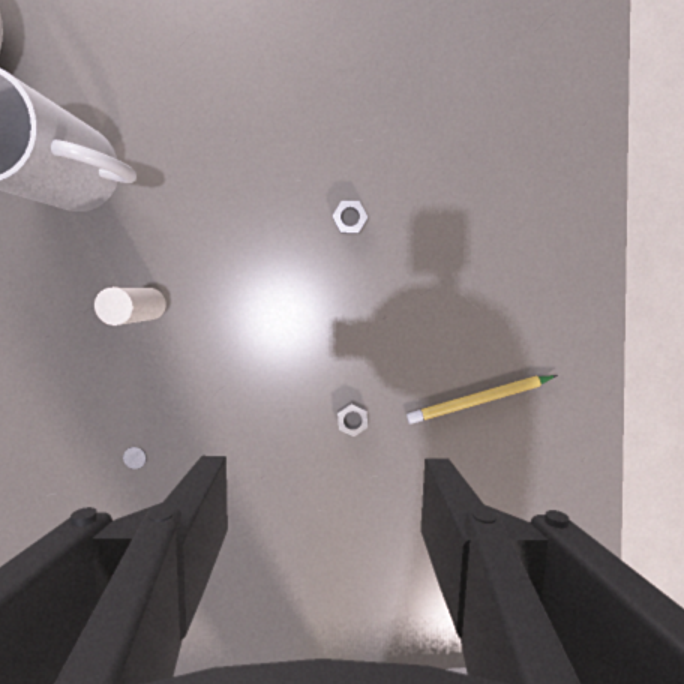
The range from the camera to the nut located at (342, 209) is 400 millimetres.
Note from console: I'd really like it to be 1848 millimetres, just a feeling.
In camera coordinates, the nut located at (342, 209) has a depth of 400 millimetres.
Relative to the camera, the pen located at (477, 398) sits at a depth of 422 millimetres.
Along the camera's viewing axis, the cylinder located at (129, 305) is 354 millimetres out.
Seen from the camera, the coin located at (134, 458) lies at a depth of 435 millimetres.
